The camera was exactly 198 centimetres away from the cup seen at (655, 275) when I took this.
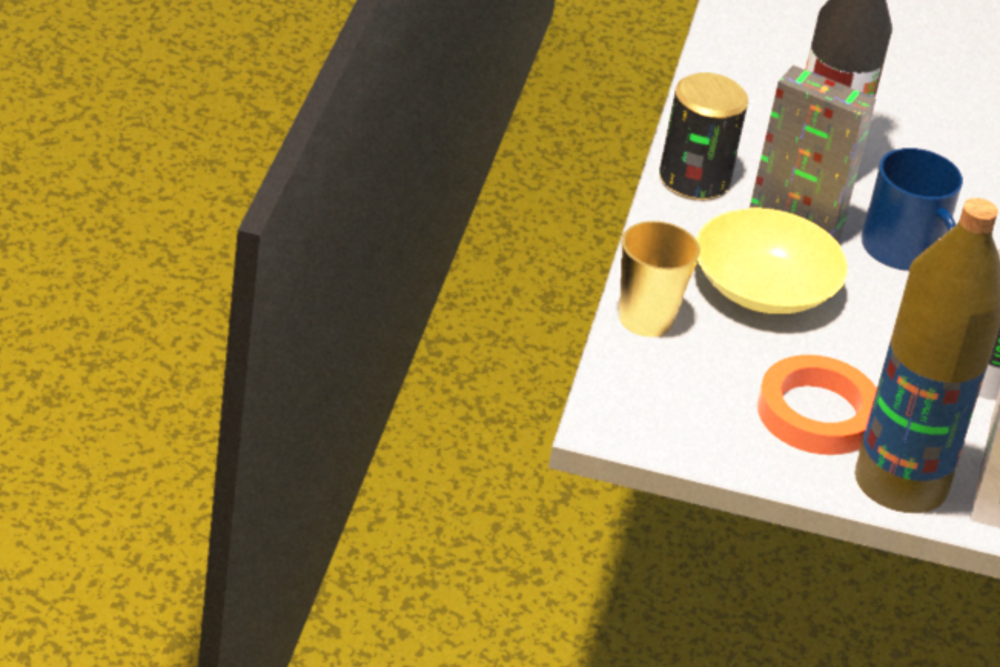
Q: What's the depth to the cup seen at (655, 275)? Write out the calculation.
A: Distance ≈ 198.0 cm (from the question)
No estimate is needed, so the answer is 198.0 cm.
